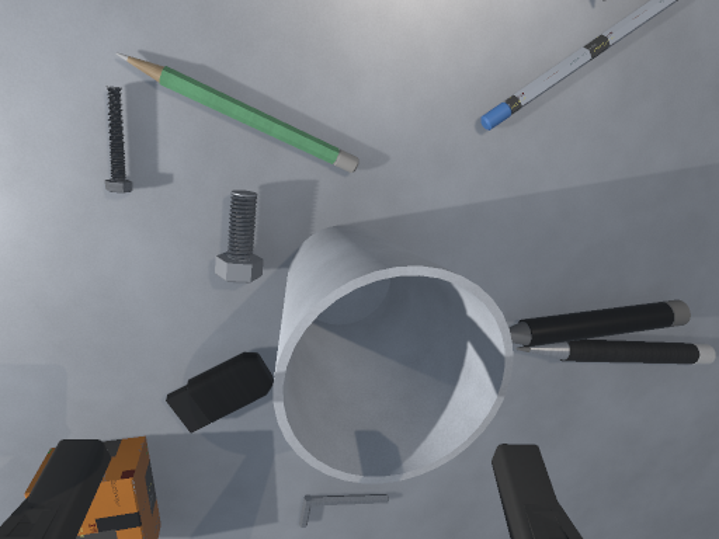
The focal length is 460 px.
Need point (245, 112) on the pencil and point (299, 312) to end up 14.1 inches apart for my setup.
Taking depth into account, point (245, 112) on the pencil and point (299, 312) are 4 inches apart.
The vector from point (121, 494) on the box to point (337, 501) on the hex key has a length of 4.9 inches.
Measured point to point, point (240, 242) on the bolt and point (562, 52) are 7.1 inches apart.
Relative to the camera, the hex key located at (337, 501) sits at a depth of 11.1 inches.
